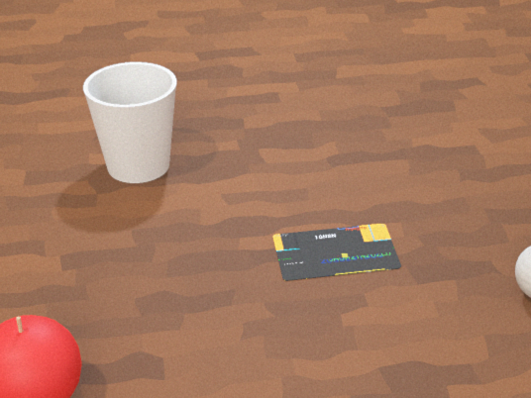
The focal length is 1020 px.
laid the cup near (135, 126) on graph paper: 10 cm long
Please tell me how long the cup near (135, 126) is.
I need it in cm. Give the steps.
True size = 10.0 cm (your figure)
There's nothing to calculate: the length is 10.0 cm.
